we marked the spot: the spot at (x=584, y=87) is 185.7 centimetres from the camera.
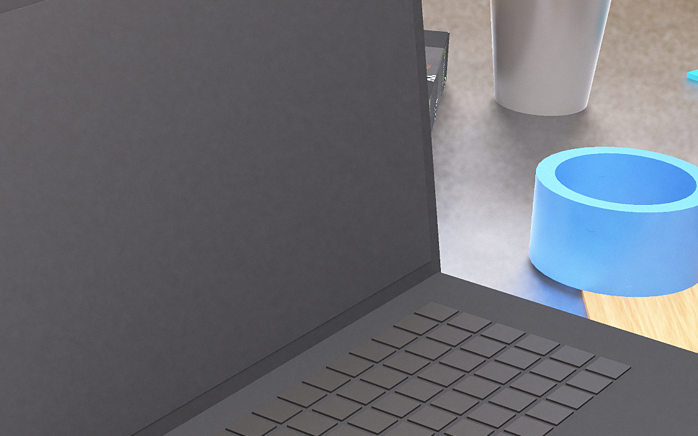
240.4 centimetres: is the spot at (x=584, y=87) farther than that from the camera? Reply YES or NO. NO
